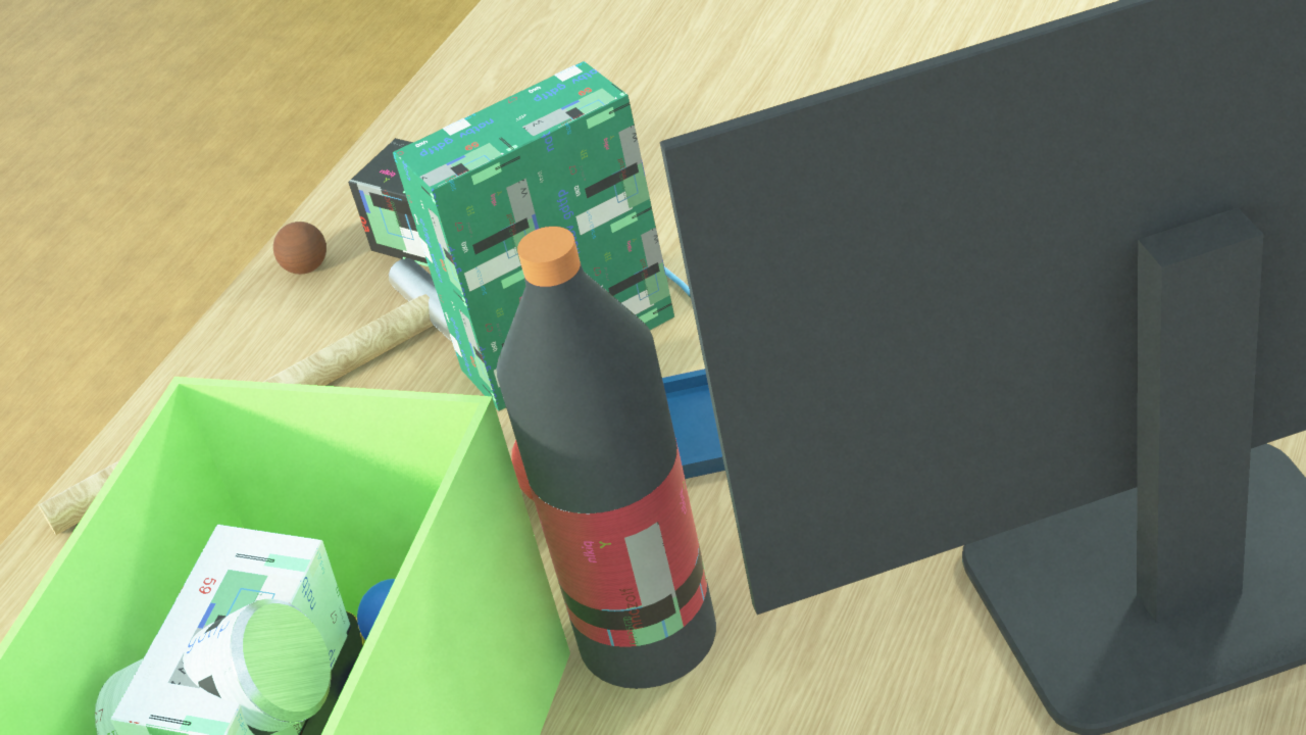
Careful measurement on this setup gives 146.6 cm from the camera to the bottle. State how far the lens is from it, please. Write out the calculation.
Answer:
Depth ~ 146.6 cm (from the question)
So the depth is 146.6 cm.
